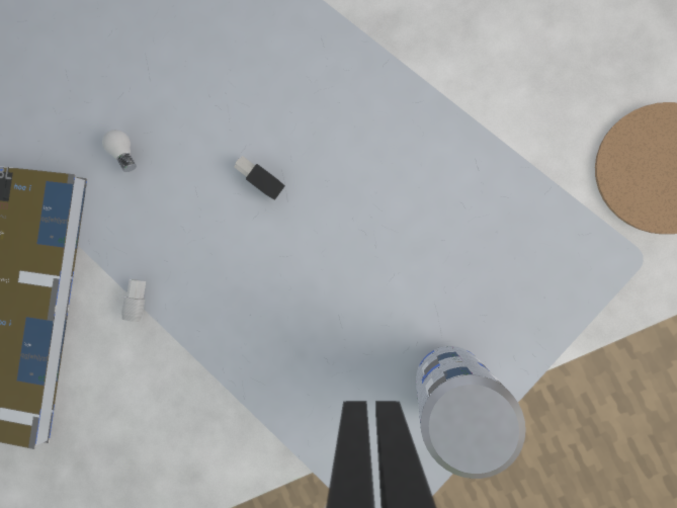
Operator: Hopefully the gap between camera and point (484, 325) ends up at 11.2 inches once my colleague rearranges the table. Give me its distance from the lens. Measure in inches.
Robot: roughly 15.4 inches
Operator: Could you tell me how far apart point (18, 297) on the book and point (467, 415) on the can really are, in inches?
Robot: roughly 14.9 inches
